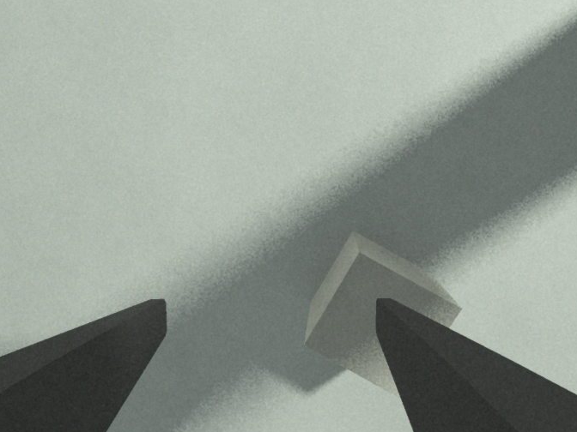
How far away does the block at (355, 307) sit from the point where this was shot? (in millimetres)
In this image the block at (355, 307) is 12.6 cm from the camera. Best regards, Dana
126 millimetres.

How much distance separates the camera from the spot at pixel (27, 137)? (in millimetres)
174 millimetres.

